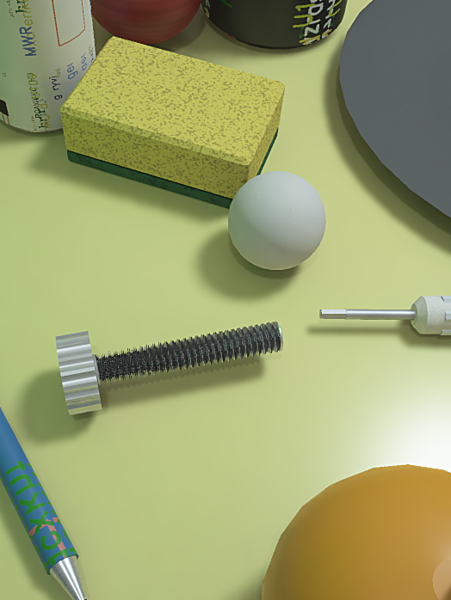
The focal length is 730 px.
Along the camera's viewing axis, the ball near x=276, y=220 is 278 millimeters out.
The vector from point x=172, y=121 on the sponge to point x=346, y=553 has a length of 201 millimeters.
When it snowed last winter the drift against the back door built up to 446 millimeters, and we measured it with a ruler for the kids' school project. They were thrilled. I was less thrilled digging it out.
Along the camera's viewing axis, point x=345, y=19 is 413 millimeters out.
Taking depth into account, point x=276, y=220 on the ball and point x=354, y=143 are 100 millimeters apart.
